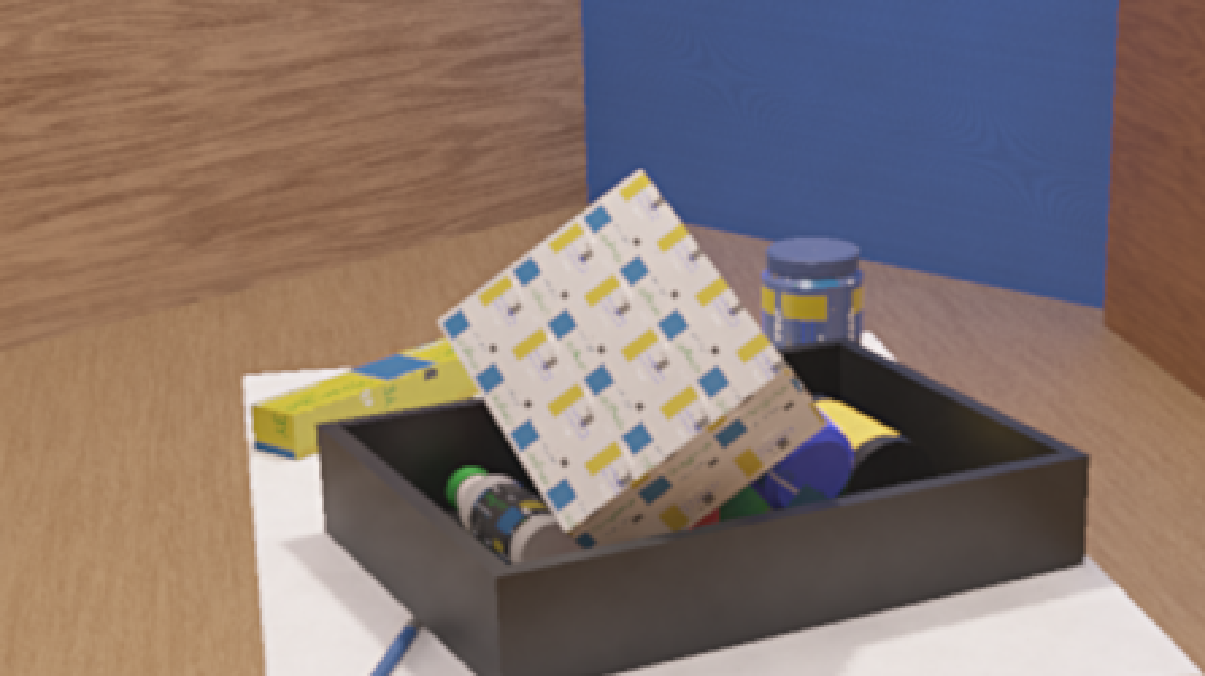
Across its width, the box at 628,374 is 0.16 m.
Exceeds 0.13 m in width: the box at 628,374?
Yes

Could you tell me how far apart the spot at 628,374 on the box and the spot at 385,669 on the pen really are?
~0.23 m

